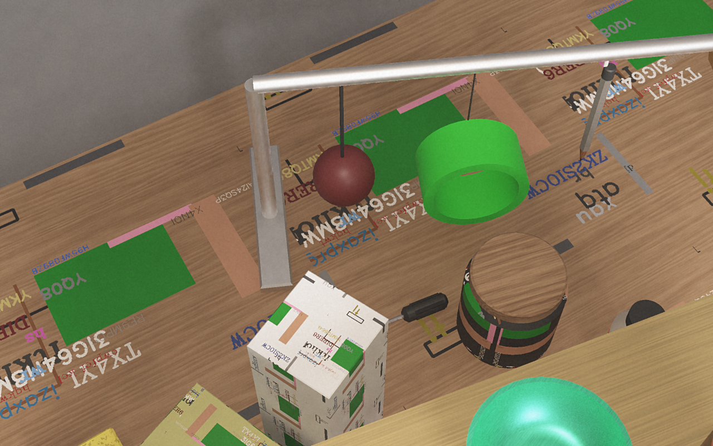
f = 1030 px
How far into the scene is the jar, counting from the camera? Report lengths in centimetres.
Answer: 82.8 centimeters
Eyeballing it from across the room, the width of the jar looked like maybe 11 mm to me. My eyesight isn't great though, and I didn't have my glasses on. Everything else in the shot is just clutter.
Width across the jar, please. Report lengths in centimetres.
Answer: 8.4 centimeters
